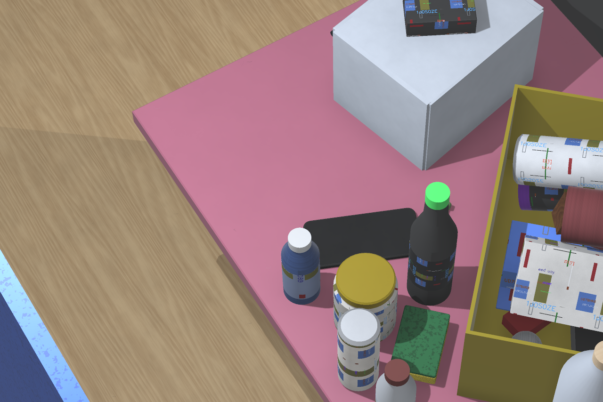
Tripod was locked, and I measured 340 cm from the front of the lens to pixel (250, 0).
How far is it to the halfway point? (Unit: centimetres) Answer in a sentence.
That comes to 170 cm.

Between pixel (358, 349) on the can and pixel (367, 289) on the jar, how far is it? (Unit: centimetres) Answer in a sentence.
It comes to 9 cm.

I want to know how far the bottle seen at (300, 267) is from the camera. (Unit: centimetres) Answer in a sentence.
The depth is 203 cm.

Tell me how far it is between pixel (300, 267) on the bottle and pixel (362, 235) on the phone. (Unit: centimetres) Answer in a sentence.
I get 16 cm.

